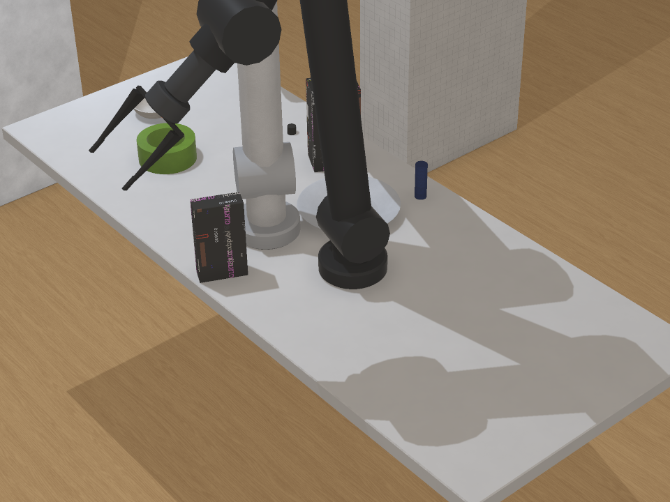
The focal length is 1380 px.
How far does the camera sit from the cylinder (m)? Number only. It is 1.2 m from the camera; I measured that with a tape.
1.2
